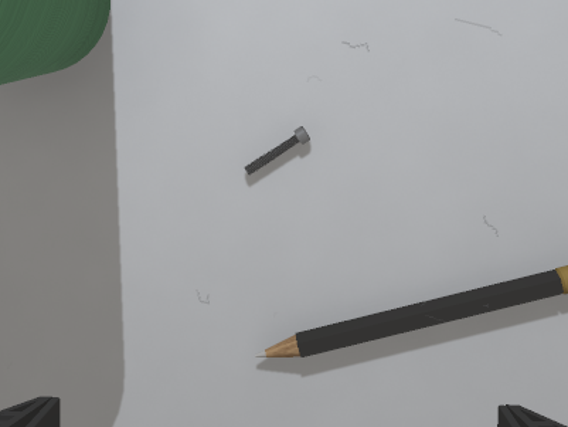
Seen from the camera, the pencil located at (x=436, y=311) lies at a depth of 0.243 m.
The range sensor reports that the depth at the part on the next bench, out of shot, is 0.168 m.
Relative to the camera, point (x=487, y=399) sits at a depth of 0.259 m.
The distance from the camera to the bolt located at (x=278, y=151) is 0.238 m.
